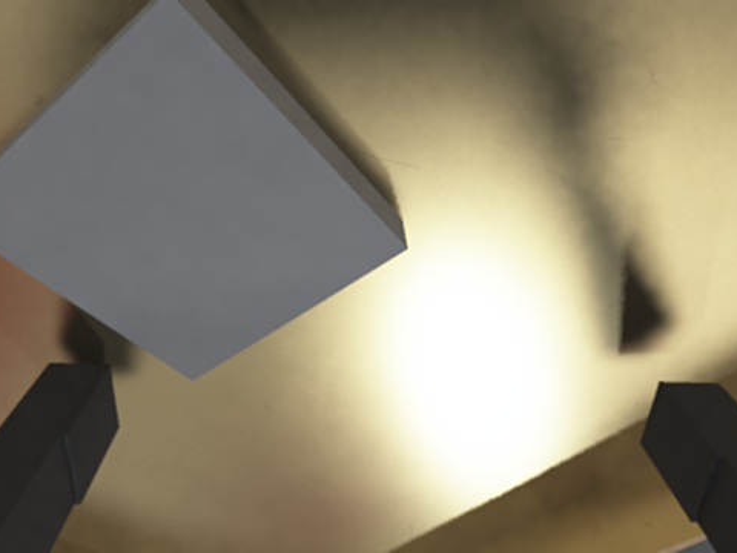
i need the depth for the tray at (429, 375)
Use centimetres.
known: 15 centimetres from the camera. 15 centimetres
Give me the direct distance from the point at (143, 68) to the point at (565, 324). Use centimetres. 10.2 centimetres
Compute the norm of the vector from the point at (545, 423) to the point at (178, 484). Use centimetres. 10.4 centimetres
